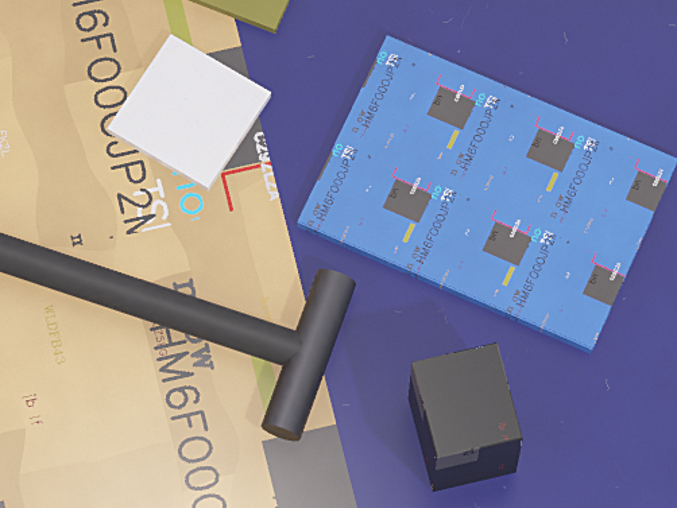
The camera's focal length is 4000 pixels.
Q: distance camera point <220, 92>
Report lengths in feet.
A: 8.6
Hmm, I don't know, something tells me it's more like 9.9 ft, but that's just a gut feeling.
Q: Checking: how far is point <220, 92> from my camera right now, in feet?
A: 8.6
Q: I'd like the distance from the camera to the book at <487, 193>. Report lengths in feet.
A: 8.6
